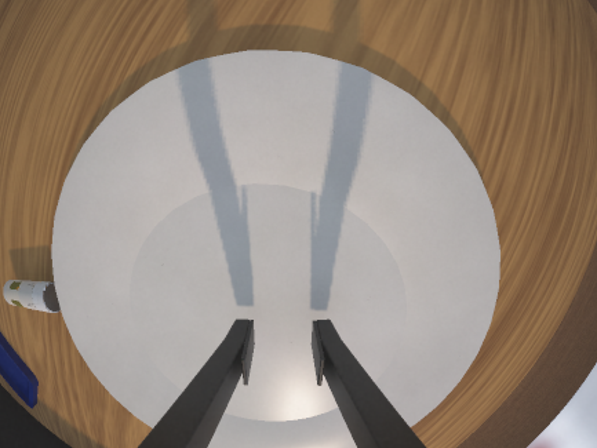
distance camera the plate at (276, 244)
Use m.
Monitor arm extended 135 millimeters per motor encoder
around 0.113 m
